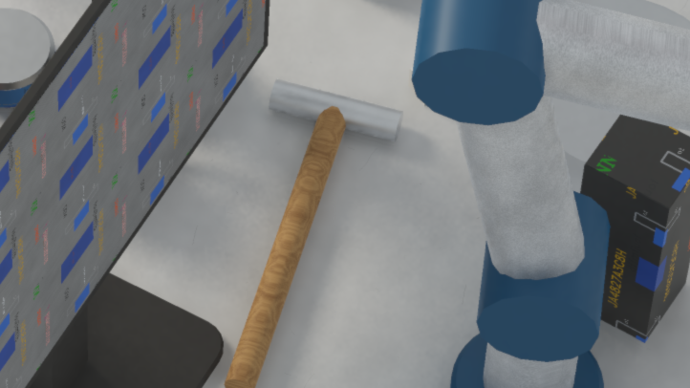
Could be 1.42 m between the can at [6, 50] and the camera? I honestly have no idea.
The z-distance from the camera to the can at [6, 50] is 3.84 m.
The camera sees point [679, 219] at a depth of 3.63 m.
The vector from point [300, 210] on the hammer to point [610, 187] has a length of 0.3 m.
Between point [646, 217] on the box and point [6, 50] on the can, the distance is 0.59 m.
